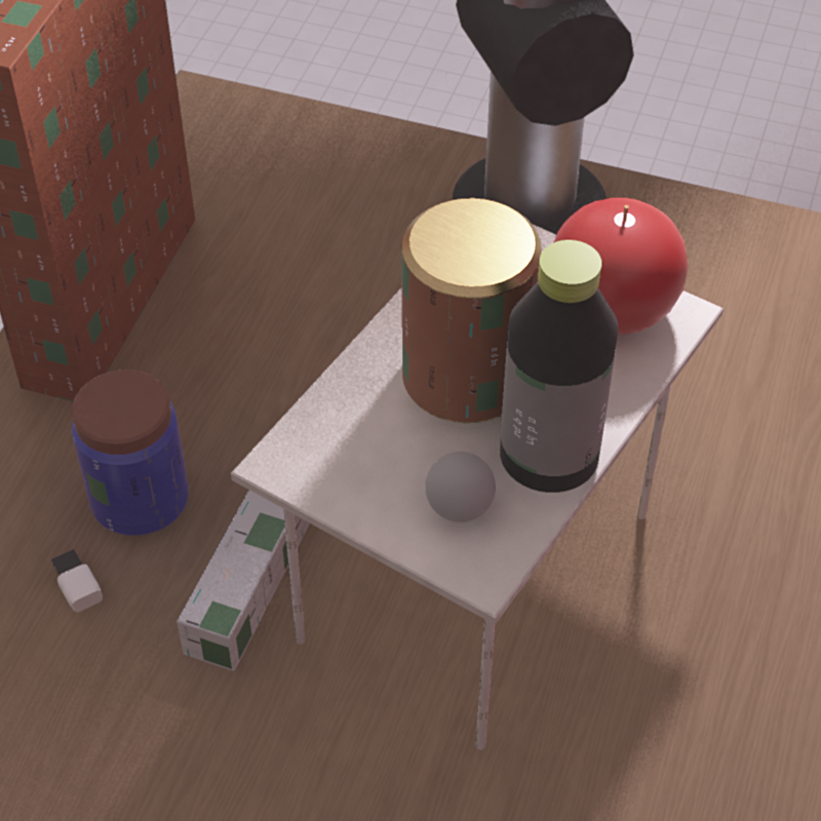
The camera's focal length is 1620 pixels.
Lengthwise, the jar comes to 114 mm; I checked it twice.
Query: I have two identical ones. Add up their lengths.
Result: 228 mm
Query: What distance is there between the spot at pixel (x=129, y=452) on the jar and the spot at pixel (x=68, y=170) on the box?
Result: Approximately 189 mm
